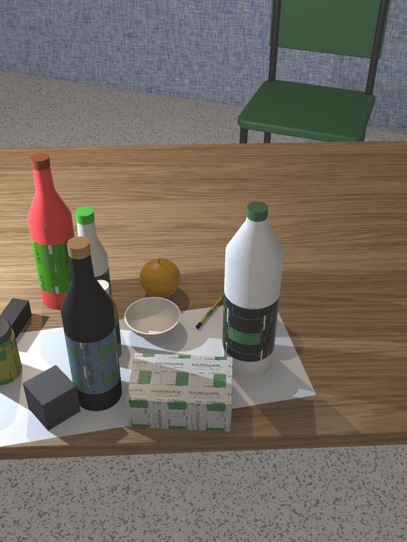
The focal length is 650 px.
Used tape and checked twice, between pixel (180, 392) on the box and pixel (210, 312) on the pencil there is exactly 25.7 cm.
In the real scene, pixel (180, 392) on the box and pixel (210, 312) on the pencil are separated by 25.7 cm, point to point.
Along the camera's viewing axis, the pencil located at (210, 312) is 120.7 cm out.
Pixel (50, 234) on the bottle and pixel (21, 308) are 15.4 cm apart.
